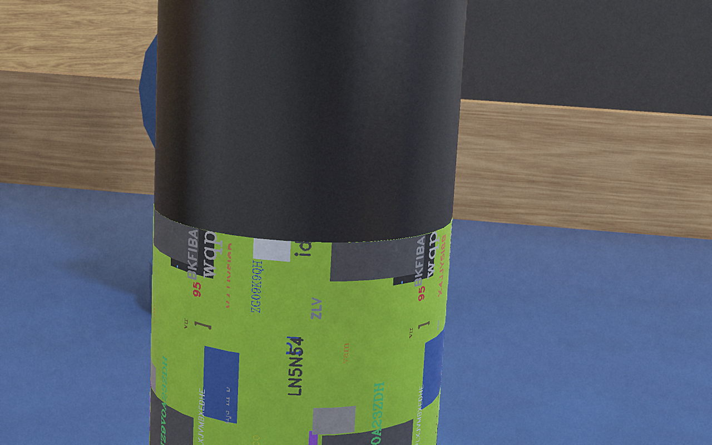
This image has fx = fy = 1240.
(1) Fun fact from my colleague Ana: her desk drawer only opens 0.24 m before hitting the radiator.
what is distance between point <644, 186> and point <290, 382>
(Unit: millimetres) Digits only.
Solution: 817
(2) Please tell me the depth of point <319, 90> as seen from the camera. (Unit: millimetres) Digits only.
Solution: 316
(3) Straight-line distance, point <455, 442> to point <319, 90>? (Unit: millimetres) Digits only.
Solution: 325
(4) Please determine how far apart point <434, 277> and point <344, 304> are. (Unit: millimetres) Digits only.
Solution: 32
